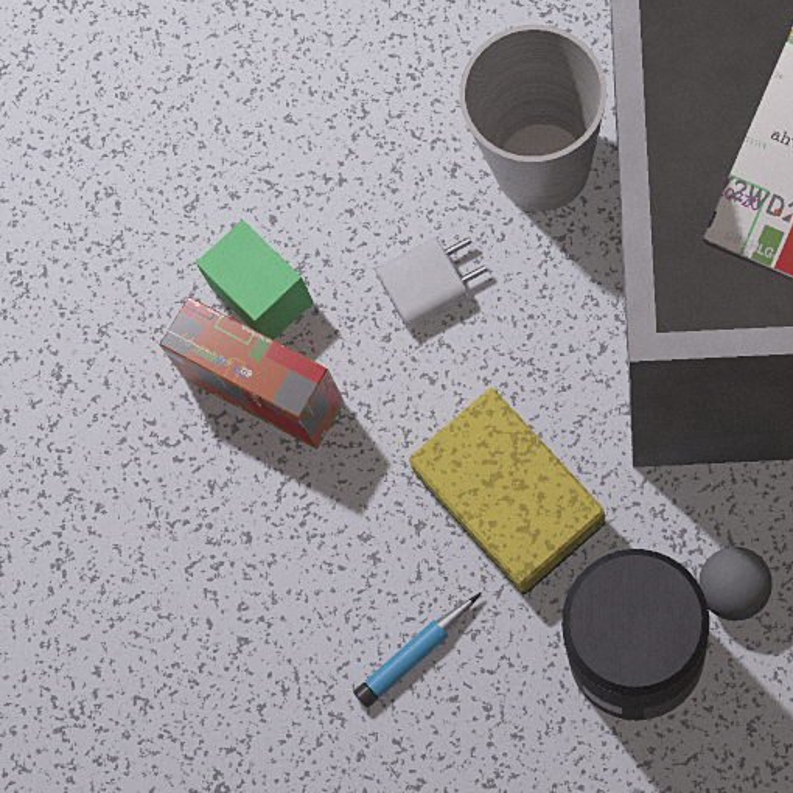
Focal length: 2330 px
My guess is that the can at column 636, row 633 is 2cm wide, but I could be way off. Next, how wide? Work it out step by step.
Distance ≈ 116.0 cm
Opposite edges: (563, 634), (708, 634)
Span in the image = 708 - 563 = 145 px
Real span = distance × span in the image / focal length = 116.0 × 145 / 2330 = 7.2 cm
